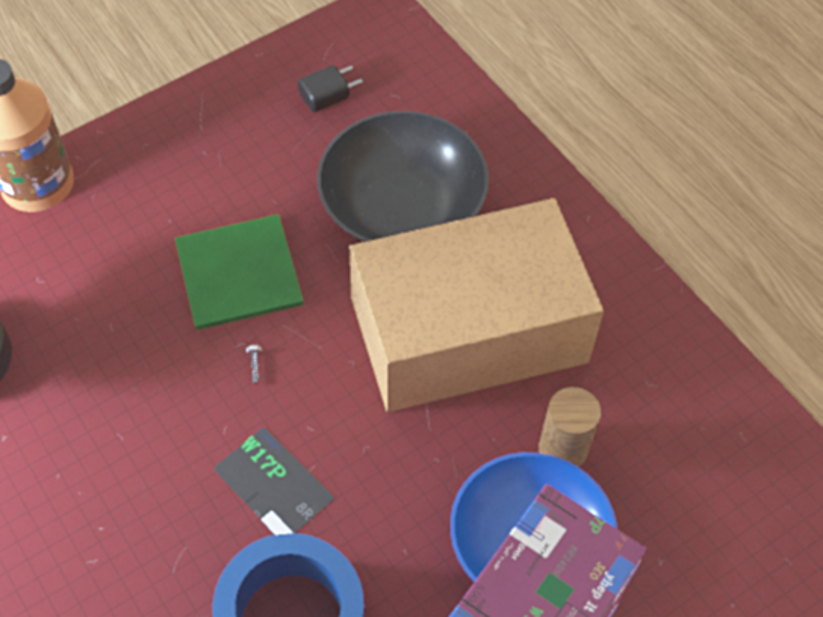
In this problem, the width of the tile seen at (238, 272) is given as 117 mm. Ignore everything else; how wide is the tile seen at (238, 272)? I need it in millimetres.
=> 117mm
